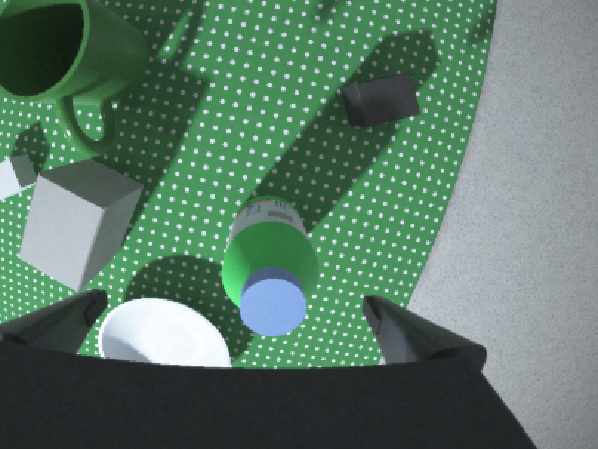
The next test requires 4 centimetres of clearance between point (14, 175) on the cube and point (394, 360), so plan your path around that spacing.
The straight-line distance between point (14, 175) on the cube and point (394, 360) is 28 centimetres.
